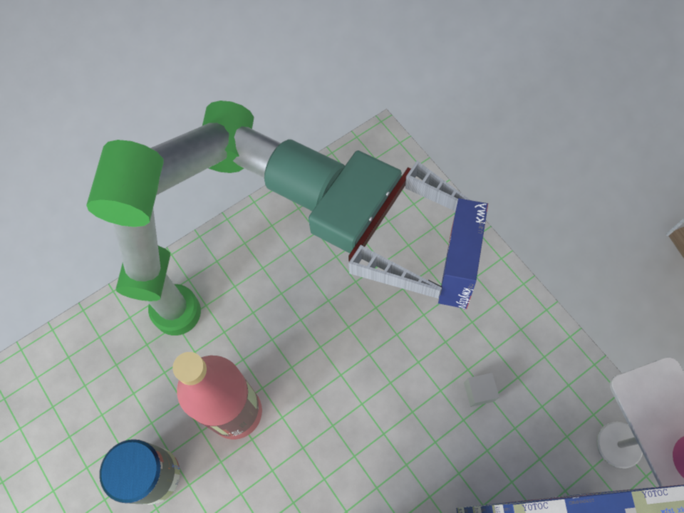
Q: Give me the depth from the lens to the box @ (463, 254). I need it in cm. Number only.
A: 60.6
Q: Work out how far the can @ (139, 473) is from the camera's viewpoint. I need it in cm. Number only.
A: 79.1
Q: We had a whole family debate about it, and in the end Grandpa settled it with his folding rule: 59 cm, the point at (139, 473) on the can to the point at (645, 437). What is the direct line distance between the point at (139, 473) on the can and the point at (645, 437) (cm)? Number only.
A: 59
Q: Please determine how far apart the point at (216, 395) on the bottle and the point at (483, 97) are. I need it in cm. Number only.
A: 163.1
